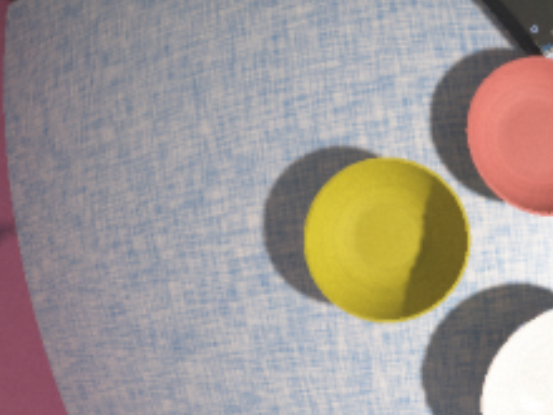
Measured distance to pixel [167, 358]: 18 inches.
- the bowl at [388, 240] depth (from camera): 15.1 inches
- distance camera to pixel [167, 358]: 18 inches
